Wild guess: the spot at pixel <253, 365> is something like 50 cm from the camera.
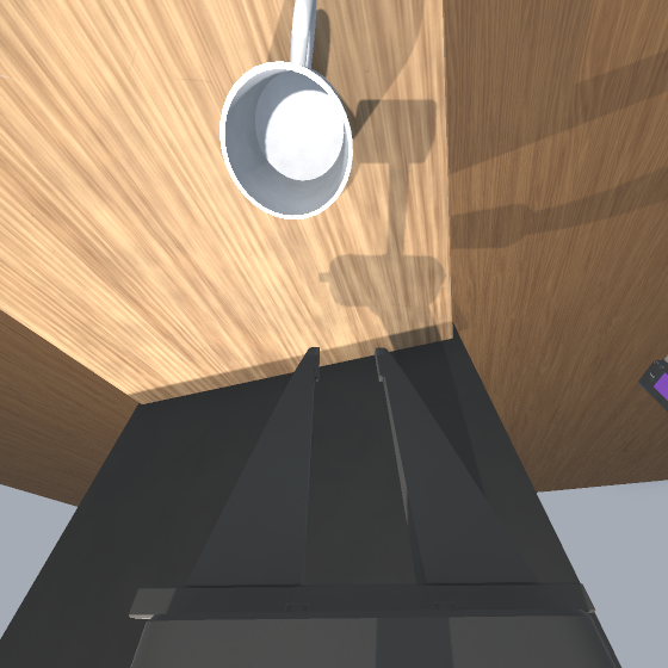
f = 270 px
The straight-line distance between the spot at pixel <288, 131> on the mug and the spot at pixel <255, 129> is 3 cm.
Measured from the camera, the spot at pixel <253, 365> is 49.3 cm away.
